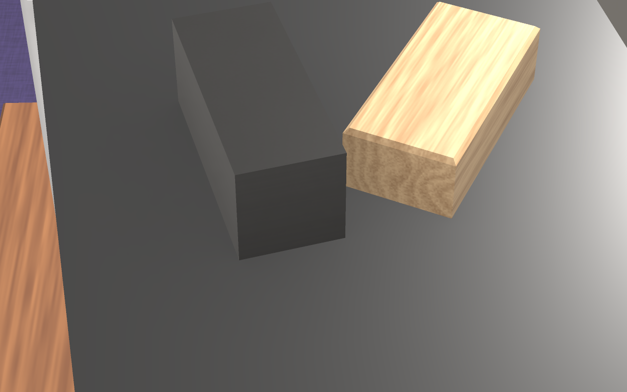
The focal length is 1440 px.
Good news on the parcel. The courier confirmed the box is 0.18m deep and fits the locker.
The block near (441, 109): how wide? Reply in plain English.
Width-wise, the block near (441, 109) comes in at 0.04m.

